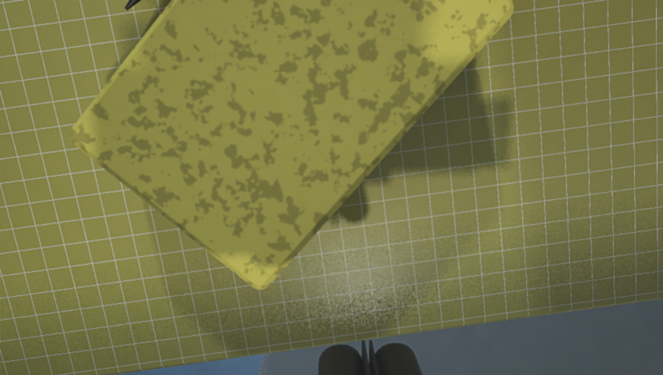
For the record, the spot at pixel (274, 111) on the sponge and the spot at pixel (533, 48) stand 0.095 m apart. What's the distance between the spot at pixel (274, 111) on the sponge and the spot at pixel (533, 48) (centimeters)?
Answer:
9.5
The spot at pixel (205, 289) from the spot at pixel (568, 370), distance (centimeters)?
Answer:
58.6
